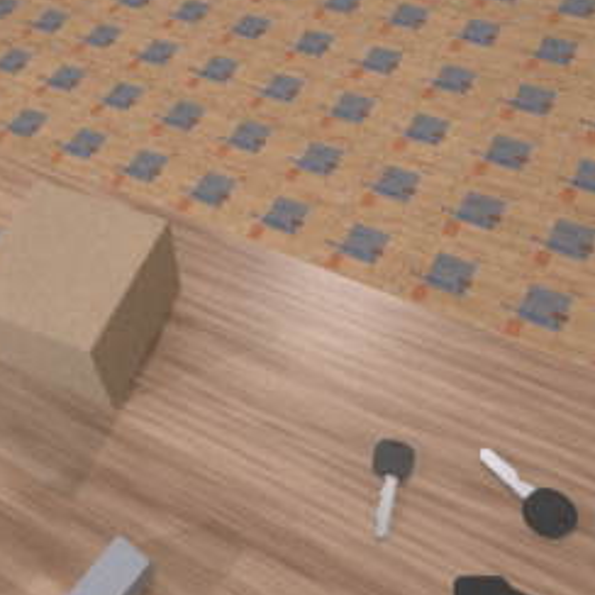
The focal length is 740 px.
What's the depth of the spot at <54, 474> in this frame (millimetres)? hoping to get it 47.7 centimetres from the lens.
382 mm.

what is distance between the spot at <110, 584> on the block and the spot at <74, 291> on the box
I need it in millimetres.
145 mm.

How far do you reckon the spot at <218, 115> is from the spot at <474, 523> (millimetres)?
1506 mm.

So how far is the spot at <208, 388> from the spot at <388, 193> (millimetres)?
1273 mm.

